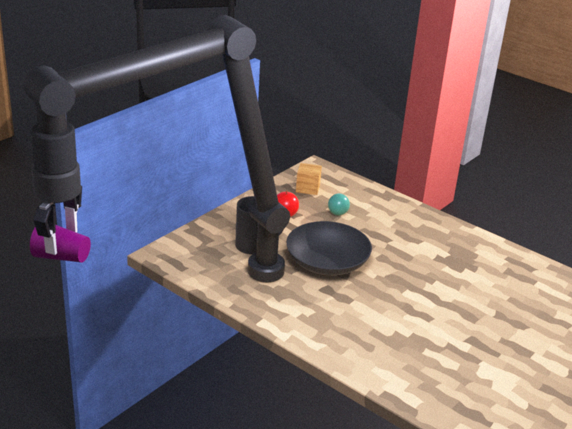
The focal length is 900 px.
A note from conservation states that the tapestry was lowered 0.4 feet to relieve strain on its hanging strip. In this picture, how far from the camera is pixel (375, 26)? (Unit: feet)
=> 18.3
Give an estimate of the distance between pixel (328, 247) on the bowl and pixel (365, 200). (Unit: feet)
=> 0.8
